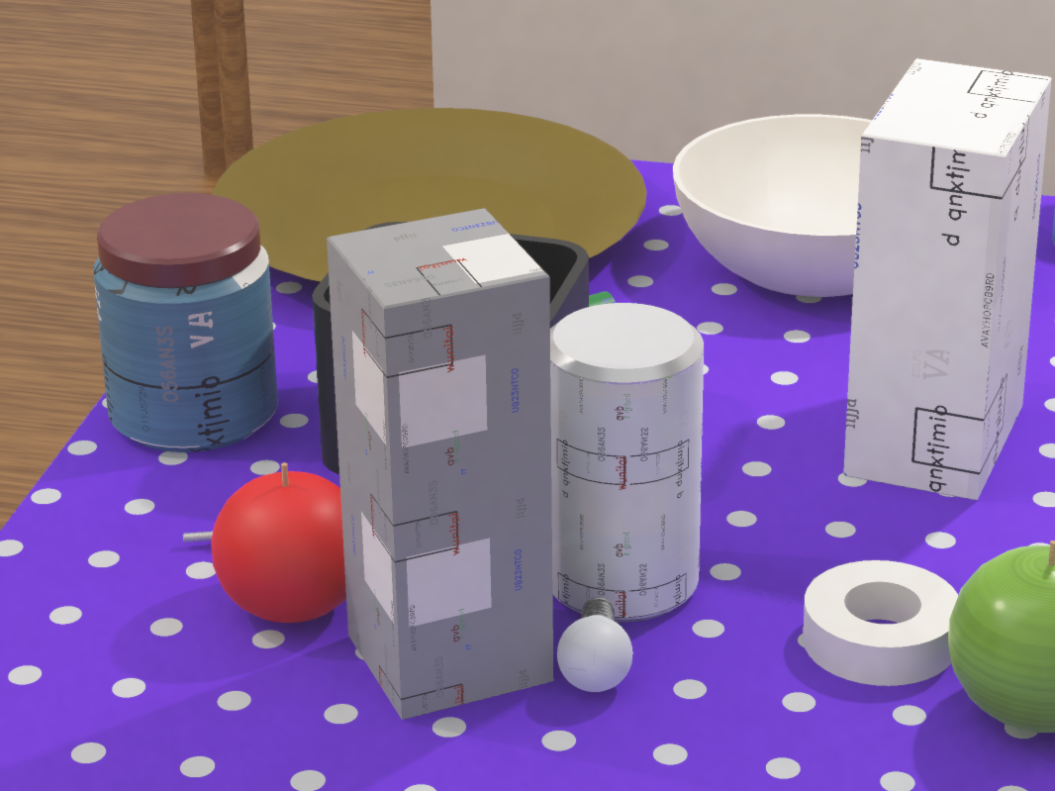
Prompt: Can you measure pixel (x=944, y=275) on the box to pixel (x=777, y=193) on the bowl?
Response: 304 mm.

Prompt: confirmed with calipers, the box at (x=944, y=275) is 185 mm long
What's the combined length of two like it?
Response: 370 mm.

